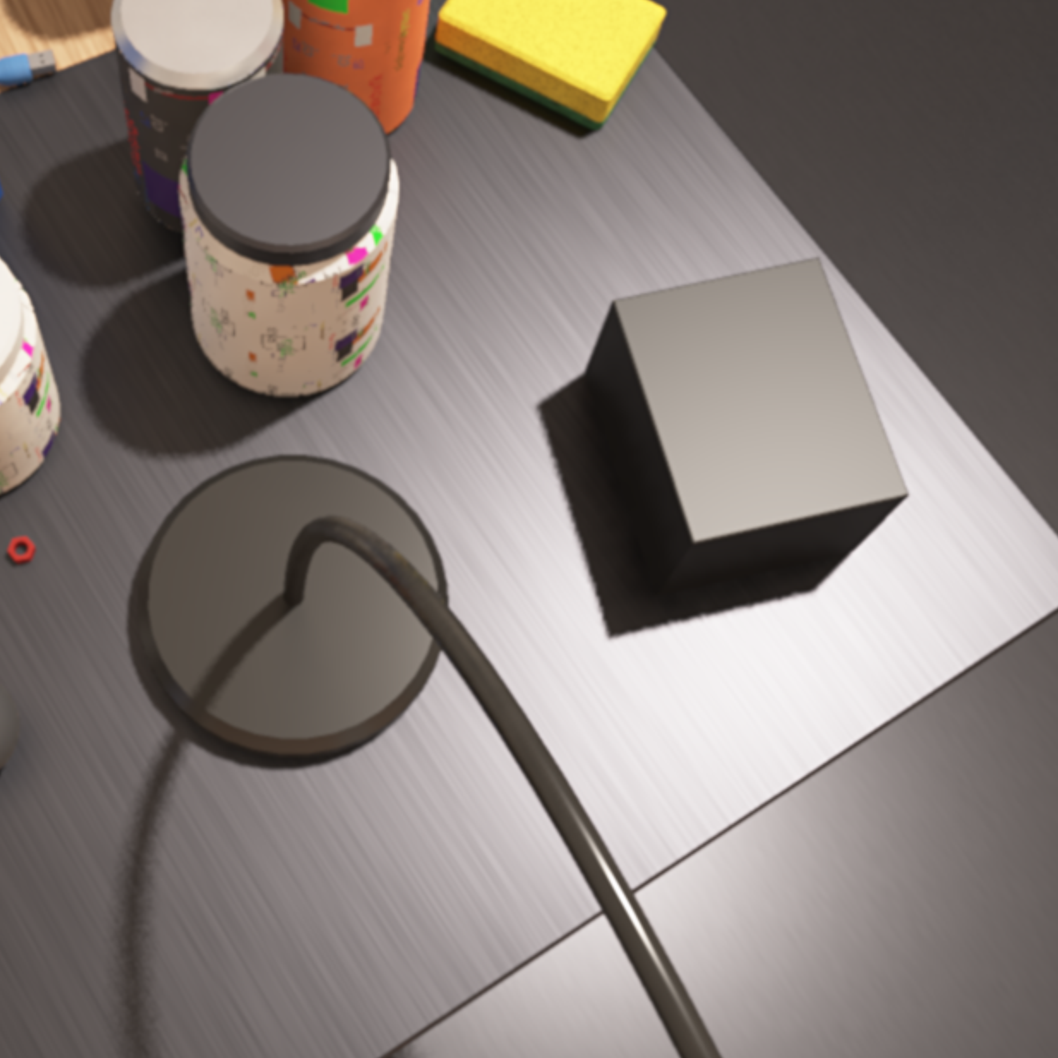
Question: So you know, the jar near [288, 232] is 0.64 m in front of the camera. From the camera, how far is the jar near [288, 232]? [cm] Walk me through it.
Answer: Depth ≈ 64.0 cm (your figure)
So the depth is 64.0 cm.
